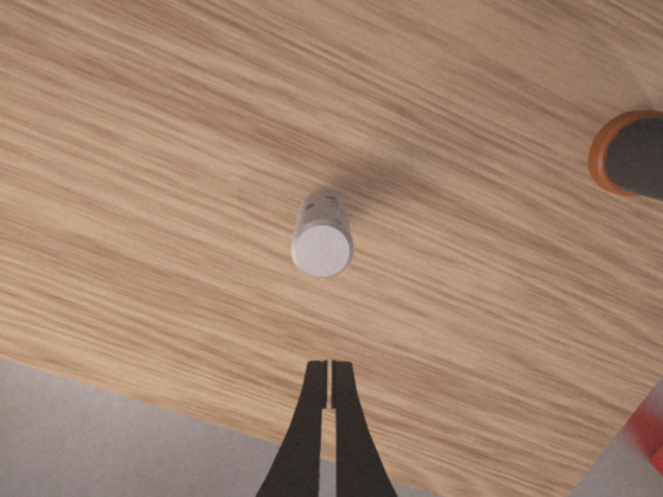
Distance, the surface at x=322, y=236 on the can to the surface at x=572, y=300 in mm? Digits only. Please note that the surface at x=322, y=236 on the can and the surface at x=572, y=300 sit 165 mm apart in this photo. 165
